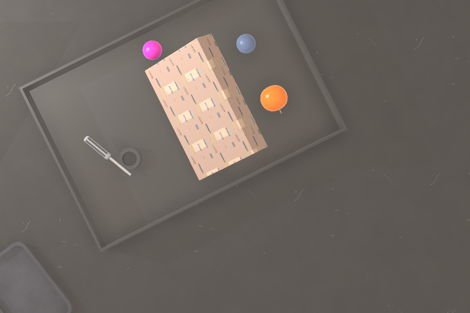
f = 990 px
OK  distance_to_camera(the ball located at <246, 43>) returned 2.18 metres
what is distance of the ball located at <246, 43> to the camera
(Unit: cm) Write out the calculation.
Depth ≈ 218.0 cm (your figure)
No estimate is needed, so the answer is 218.0 cm.
